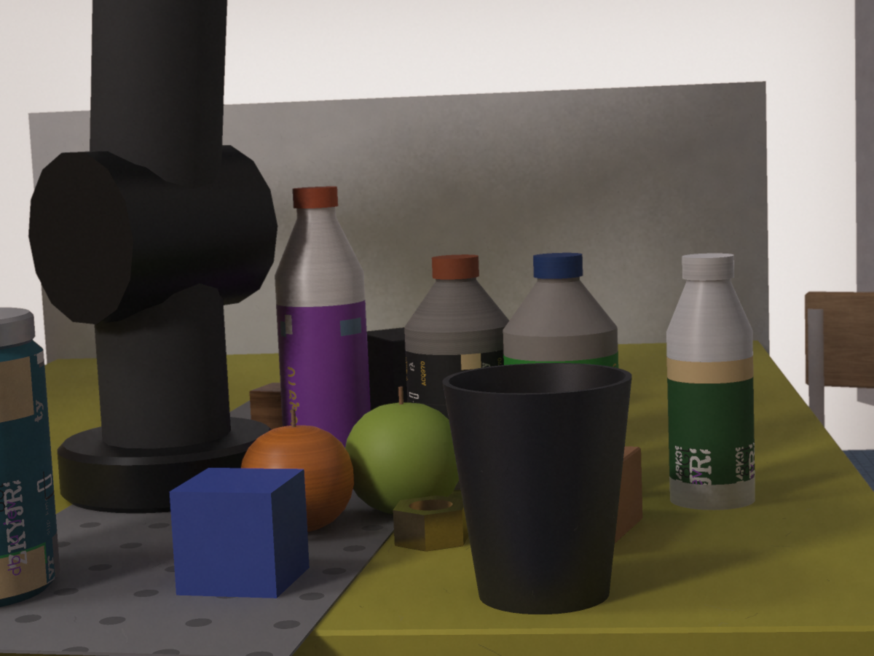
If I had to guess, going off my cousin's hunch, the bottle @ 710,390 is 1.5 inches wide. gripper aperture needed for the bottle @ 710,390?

2 inches

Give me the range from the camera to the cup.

28 inches

